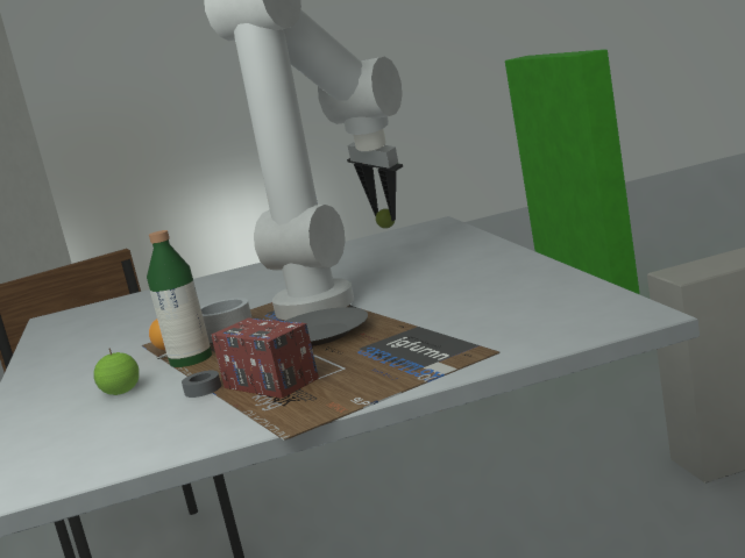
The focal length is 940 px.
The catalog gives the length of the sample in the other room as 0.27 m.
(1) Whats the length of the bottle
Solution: 0.21 m
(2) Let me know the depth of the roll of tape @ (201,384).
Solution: 1.33 m
